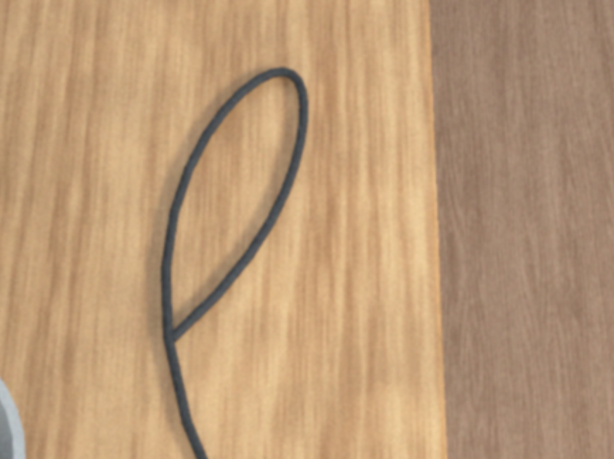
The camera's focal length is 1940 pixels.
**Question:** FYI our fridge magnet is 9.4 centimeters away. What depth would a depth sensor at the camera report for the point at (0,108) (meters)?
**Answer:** Approximately 0.695 m.

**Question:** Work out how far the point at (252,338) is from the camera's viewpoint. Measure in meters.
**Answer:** Approximately 0.642 m.

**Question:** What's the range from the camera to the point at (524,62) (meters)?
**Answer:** Approximately 1.704 m.

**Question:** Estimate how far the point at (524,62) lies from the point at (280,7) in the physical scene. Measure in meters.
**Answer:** Approximately 0.996 m.

